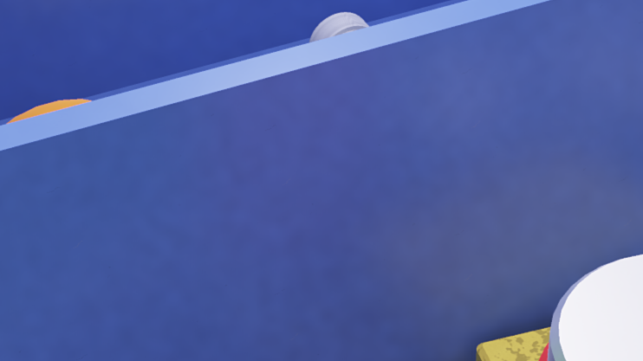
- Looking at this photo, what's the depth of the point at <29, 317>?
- 0.43m
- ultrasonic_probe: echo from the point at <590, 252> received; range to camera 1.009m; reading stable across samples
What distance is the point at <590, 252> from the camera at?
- 1.009m
